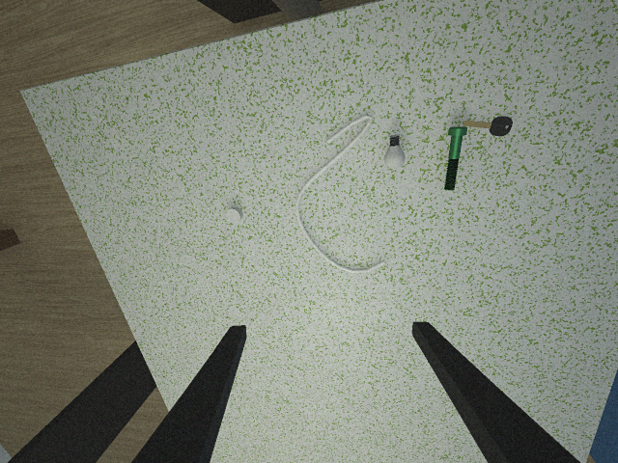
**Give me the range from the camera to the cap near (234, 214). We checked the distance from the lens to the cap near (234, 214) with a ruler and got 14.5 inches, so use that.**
14.5 inches

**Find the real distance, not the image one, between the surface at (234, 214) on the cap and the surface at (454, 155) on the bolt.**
about 10.4 inches

